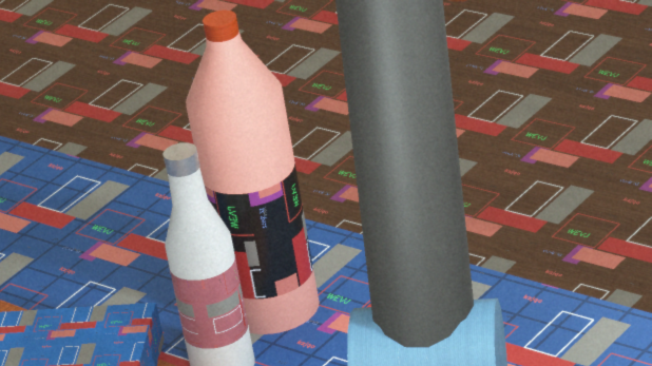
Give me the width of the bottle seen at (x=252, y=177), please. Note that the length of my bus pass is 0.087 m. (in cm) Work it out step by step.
Distance ≈ 237.0 cm
Edge pixels: (203, 180), (294, 162)
Size in pixels = sqrt((294 - 203)^2 + (180 - 162)^2) = 93 px
Focal length ≈ 2610 px
Physical size = distance * size in pixels / focal length = 237.0 * 93 / 2610 = 8.4 cm
